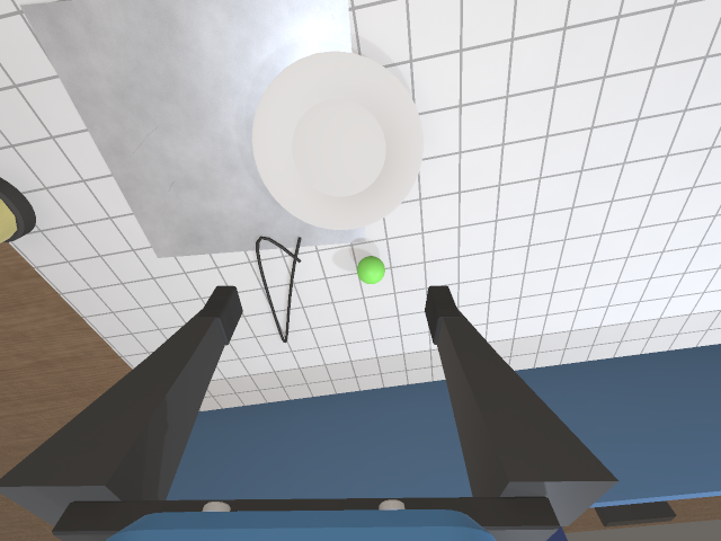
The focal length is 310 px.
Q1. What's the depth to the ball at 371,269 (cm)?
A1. 41.5 centimetres

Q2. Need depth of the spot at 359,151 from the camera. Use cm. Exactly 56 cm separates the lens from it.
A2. 56 centimetres

